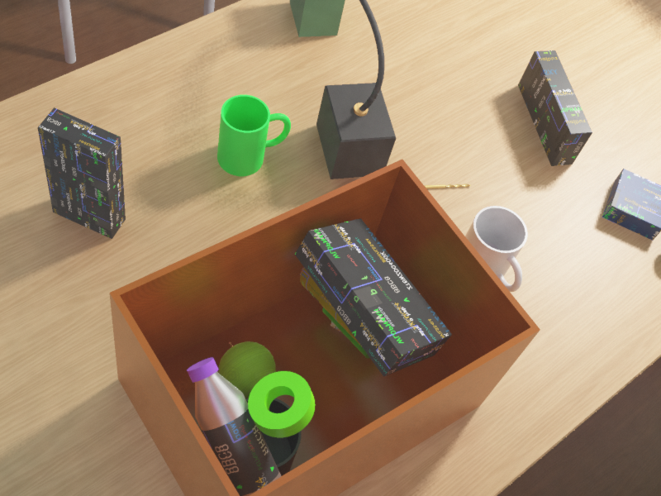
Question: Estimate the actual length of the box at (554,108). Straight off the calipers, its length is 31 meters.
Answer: I think there's been a mix-up: it looks like 0.18 meters, not 31 meters.

